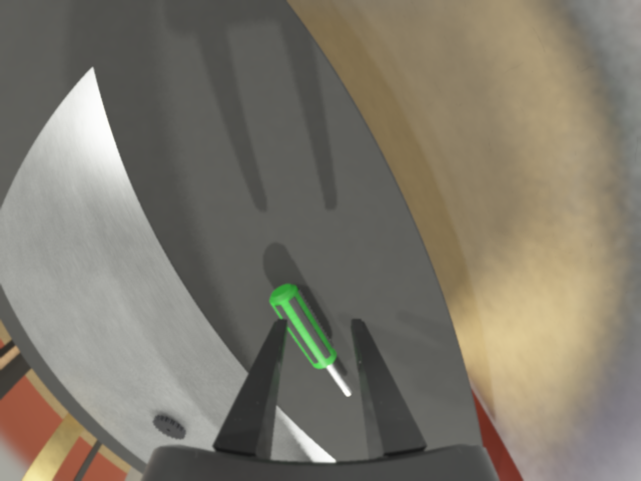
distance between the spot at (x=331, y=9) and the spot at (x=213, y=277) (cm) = 53.8
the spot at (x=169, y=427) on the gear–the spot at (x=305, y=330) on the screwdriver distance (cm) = 26.3
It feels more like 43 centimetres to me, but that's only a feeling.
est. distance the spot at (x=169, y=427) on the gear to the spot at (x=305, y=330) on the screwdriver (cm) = 26.3
